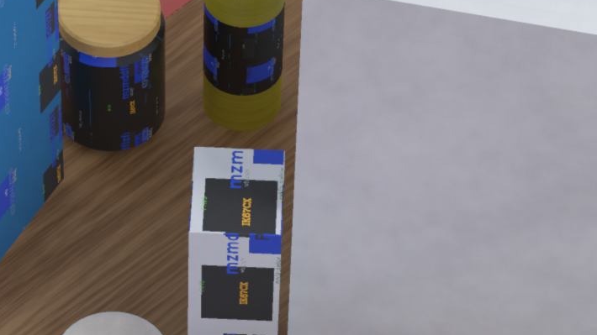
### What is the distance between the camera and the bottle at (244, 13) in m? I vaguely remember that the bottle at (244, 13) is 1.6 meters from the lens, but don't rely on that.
2.44

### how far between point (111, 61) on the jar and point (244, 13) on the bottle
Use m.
0.1

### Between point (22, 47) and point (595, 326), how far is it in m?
0.44

